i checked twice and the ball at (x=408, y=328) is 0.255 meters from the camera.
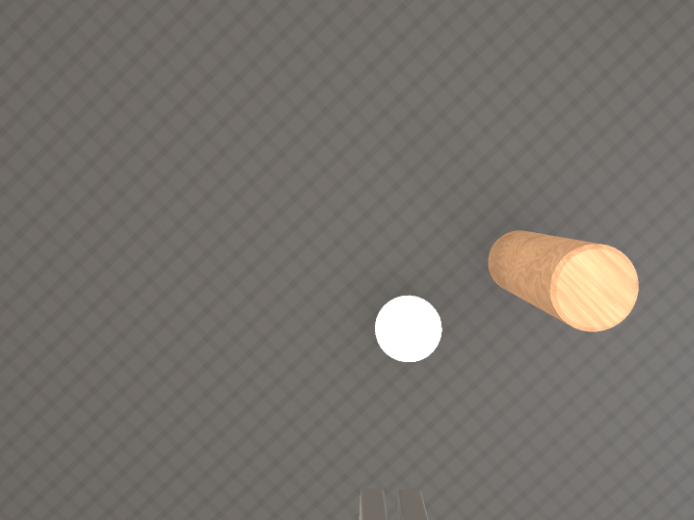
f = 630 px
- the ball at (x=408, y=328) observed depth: 0.255 meters
